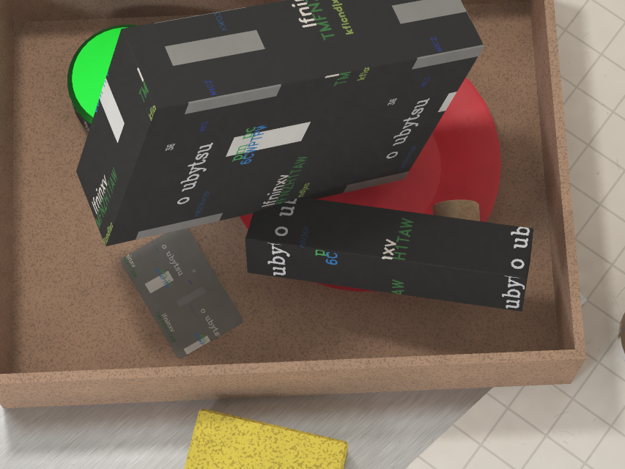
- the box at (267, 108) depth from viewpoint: 44.8 in
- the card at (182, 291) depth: 52.1 in
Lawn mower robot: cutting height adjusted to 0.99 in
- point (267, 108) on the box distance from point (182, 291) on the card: 9 in
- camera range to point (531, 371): 49.9 in
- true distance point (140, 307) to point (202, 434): 4.3 in
